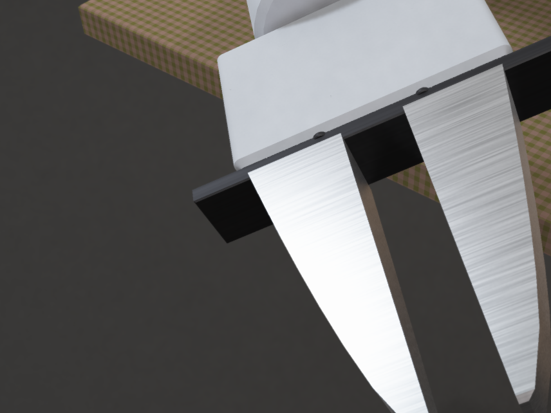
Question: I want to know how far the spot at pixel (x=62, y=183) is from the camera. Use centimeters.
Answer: 163.5 centimeters

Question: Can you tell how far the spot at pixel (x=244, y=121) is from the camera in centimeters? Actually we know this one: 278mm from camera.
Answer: 27.8 centimeters

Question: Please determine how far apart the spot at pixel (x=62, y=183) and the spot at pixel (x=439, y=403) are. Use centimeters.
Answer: 83 centimeters

